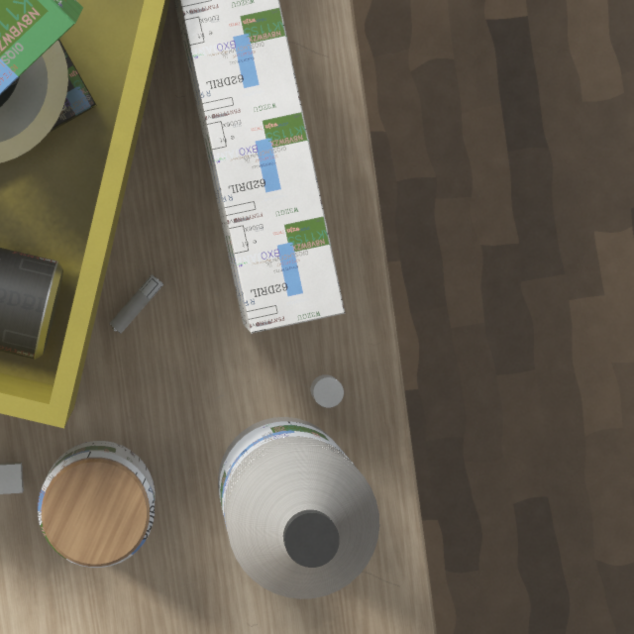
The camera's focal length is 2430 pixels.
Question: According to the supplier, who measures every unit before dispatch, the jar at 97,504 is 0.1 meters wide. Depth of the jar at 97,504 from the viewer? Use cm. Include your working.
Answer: Real size ≈ 10.0 cm (your figure)
Endpoints: (38, 504), (154, 504)
Size in the image = 154 - 38 = 116 px
Distance from the camera = focal length · real size / size in the image = 2430 · 10.0 / 116 = 209.5 cm
